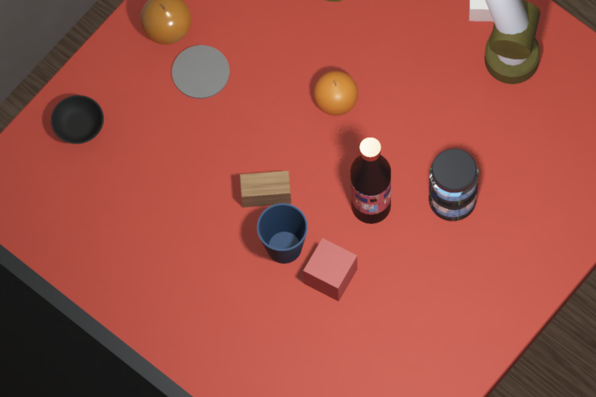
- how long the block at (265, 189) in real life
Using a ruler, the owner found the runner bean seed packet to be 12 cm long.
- ~7 cm.
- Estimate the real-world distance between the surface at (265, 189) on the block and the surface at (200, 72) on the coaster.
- ~24 cm.
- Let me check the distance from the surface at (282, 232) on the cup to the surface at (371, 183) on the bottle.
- ~20 cm.
